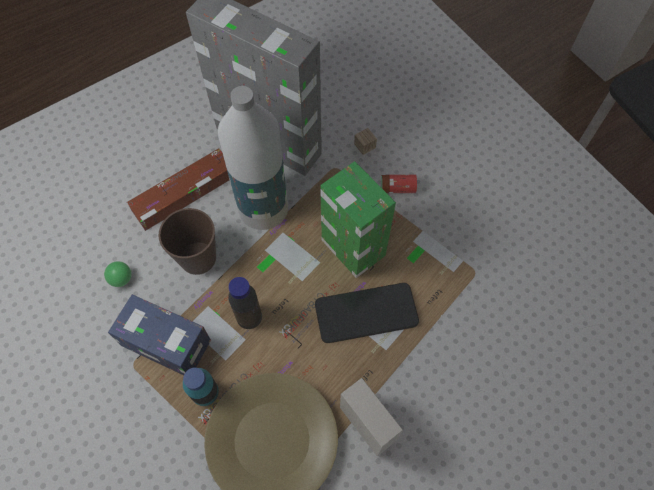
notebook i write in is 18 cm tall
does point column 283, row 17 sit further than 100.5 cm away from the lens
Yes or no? Yes.
